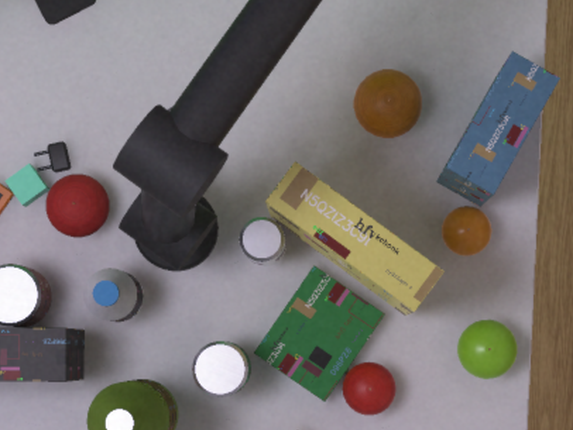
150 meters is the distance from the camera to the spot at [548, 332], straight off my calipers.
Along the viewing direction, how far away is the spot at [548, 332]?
I think there's been a mix-up: it looks like 3.38 meters, not 150 meters.
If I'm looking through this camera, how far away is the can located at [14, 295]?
2.57 meters
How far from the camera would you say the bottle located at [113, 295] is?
2.51 meters
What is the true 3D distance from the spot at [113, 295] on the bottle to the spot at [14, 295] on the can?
0.13 meters
